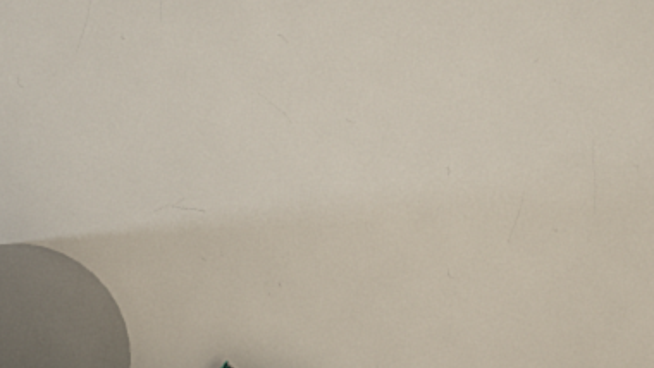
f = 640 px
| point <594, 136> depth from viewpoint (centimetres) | 20.3 |
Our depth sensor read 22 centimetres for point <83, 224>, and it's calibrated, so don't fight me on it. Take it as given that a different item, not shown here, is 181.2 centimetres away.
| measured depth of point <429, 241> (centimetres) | 20.9 |
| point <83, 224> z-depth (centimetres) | 22 |
